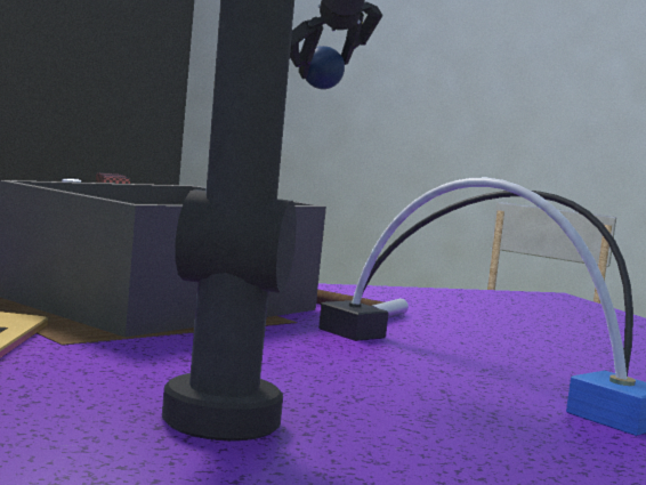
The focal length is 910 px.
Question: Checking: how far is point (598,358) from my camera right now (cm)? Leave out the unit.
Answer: 134.4

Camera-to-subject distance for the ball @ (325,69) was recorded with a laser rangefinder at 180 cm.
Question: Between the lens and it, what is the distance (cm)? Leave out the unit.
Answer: 180

